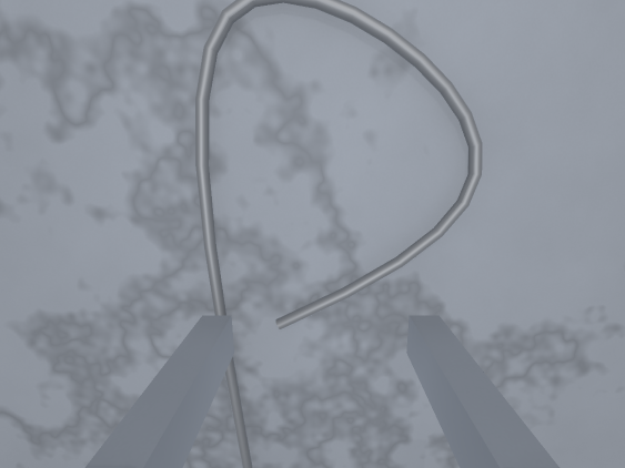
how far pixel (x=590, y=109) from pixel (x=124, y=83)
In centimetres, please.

20.8 cm.

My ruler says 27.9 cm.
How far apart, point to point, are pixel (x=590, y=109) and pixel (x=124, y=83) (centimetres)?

27.9 cm.

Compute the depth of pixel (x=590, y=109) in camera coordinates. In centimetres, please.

17.9 cm.

